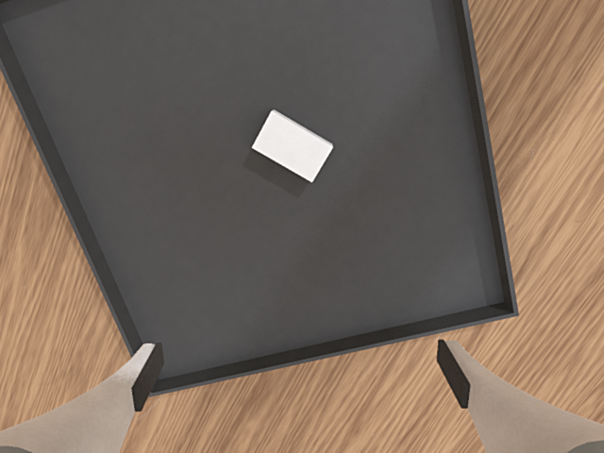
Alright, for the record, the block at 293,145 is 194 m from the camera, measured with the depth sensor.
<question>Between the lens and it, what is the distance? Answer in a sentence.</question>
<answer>I think there's been a mix-up: it looks like 194 millimetres, not 194 m.</answer>
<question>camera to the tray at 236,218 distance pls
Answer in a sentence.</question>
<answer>That's 216 millimetres.</answer>
